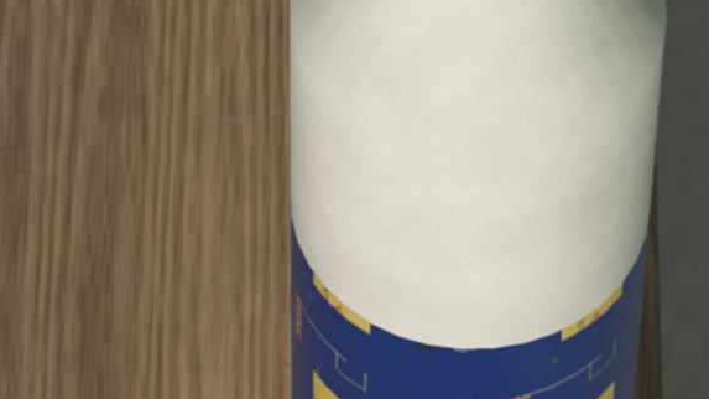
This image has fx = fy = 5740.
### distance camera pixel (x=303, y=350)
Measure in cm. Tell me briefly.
It's roughly 143 centimetres from the lens.

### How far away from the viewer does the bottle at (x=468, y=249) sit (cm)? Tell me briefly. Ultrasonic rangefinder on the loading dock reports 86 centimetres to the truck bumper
About 134 centimetres from the camera.

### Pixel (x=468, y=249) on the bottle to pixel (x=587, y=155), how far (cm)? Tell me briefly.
Estimated: 4 centimetres.

